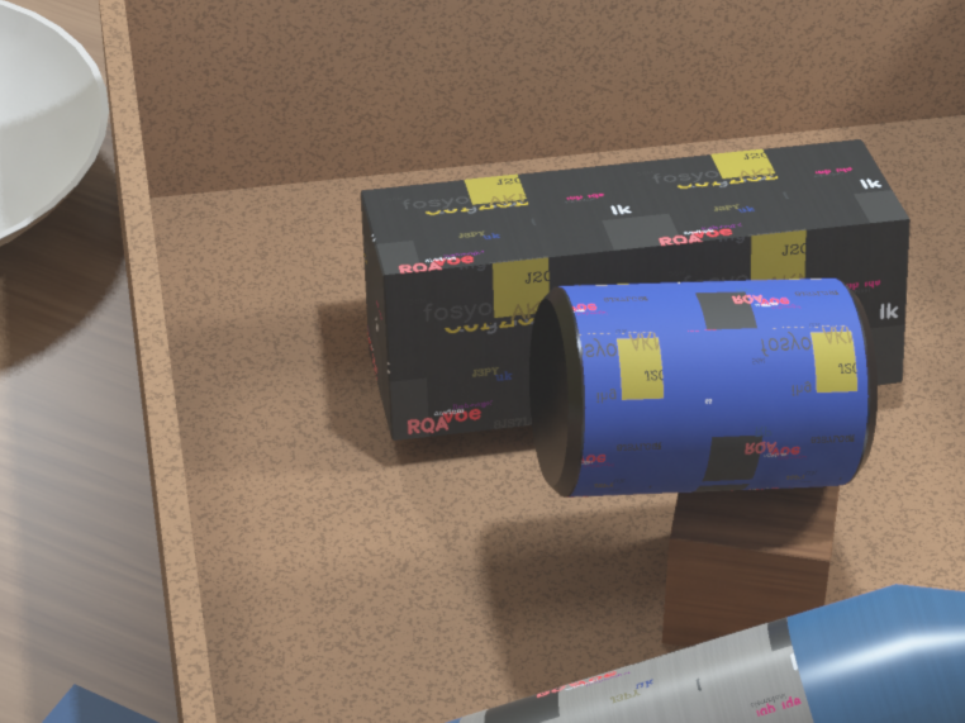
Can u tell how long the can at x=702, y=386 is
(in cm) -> 12.4 cm
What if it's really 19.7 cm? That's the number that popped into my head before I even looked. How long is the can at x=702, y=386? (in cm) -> 12.4 cm
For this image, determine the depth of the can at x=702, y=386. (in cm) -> 102.4 cm
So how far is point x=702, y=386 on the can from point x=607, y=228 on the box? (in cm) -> 13.8 cm
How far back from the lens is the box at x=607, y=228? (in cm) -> 114.8 cm
